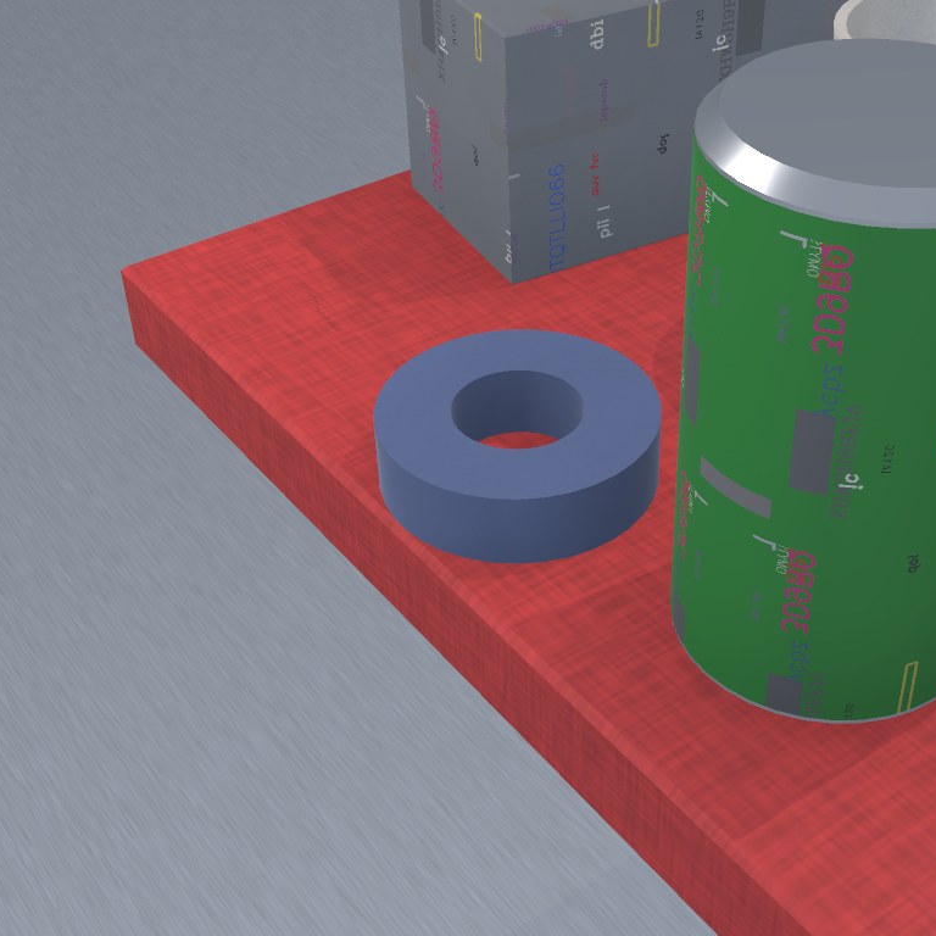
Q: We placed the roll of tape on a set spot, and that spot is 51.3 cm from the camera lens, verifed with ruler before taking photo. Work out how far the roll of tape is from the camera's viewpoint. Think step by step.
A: Distance ~ 51.3 cm (from the question)
Answer: 51.3 cm
